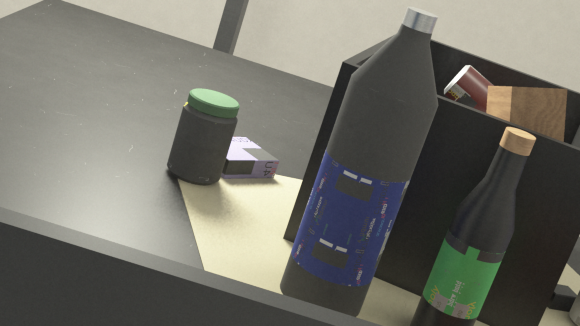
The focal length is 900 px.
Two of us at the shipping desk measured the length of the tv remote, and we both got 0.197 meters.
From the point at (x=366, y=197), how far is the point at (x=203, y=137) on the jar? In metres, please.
0.305 meters

